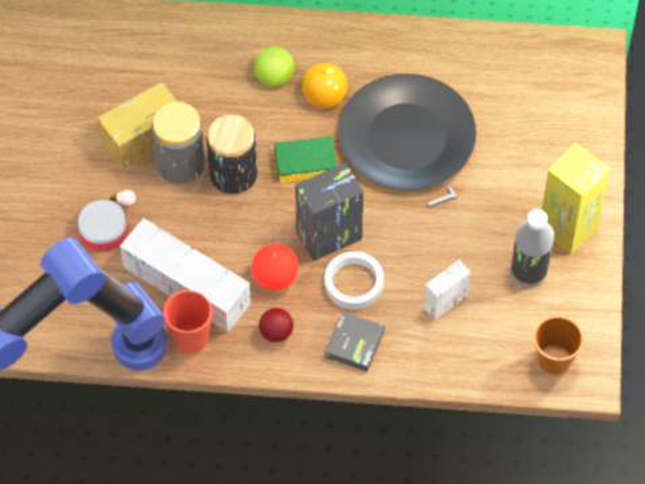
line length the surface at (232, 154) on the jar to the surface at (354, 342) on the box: 0.37 m
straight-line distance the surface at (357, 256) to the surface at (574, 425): 0.89 m
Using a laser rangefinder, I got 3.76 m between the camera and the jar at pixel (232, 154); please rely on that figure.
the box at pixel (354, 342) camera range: 3.71 m
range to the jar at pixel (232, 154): 3.76 m
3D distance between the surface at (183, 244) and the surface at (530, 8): 0.77 m
